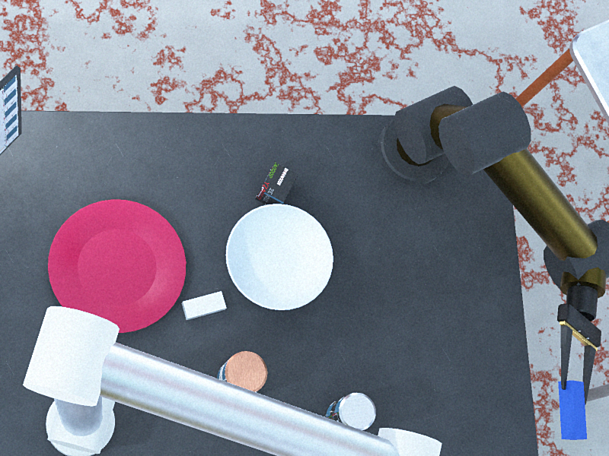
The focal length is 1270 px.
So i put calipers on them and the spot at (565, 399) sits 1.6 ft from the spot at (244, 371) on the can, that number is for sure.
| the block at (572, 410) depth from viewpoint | 6.2 ft |
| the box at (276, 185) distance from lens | 6.4 ft |
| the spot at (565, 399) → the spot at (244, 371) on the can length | 1.6 ft |
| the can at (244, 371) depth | 6 ft |
